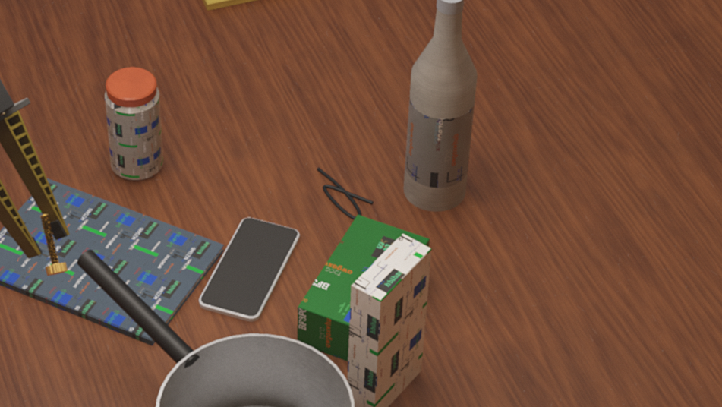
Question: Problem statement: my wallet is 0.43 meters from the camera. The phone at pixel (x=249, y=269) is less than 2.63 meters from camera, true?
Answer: yep

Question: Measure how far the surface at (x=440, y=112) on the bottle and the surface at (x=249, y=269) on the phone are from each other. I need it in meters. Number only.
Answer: 0.29

